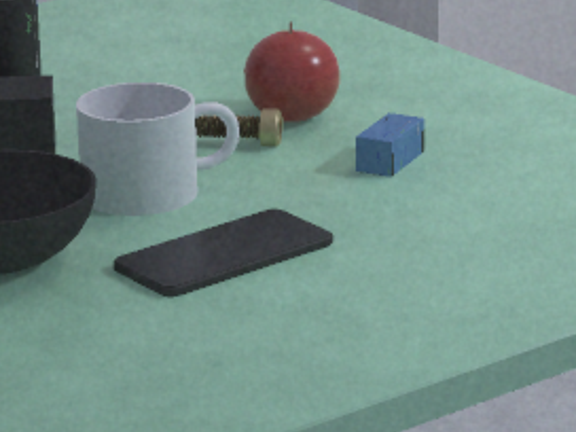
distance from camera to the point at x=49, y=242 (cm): 186
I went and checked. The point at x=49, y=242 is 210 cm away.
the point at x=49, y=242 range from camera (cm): 210
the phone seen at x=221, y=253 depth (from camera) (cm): 214
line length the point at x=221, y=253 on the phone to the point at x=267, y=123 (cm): 26
